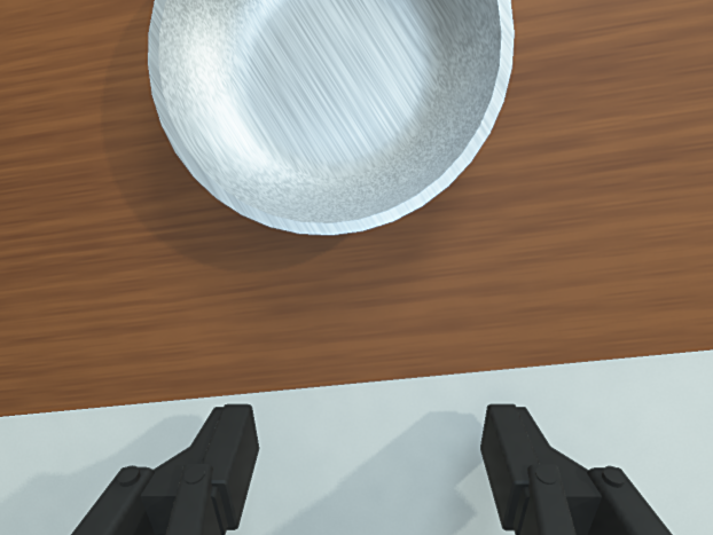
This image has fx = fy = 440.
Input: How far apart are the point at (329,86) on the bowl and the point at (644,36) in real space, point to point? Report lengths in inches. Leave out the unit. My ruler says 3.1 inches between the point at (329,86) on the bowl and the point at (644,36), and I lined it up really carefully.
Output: 3.1
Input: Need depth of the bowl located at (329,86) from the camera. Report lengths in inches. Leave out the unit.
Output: 4.5
